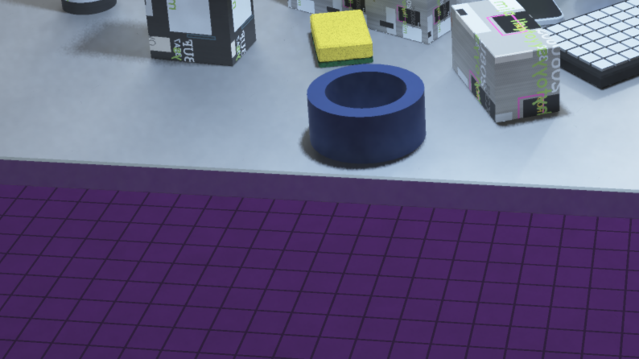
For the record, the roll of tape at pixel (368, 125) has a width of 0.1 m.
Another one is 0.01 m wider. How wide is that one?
0.11 m.
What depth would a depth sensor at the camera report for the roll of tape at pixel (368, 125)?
~1.26 m.
